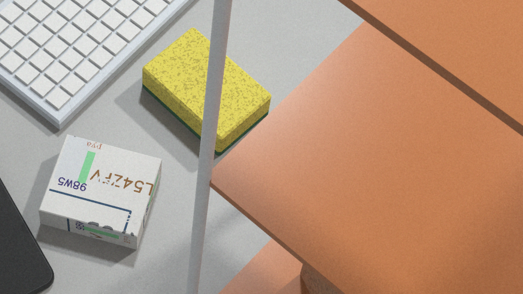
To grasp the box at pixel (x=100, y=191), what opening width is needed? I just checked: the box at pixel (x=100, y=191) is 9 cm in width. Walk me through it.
Real size ≈ 9.0 cm (from the question)
There's nothing to calculate: the width is 9.0 cm.
